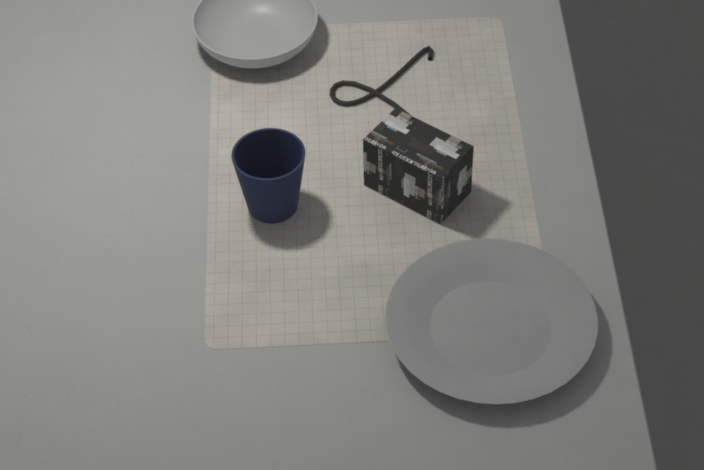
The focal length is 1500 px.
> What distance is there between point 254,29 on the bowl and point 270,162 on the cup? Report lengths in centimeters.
30 cm
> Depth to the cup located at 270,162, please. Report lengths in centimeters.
182 cm
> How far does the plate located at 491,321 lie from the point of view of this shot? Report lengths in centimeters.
169 cm
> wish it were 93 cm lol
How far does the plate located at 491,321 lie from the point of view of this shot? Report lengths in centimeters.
169 cm
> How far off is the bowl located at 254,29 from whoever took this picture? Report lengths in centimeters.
204 cm
